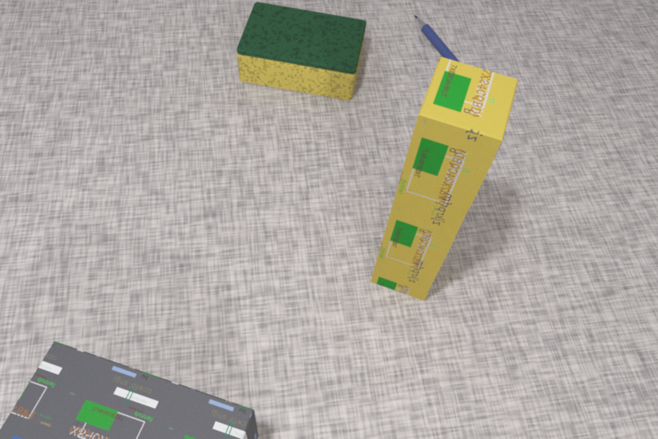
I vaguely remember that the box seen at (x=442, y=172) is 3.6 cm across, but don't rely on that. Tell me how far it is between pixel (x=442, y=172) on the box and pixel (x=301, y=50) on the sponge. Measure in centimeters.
26.3 cm
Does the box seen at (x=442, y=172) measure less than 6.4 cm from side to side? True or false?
true
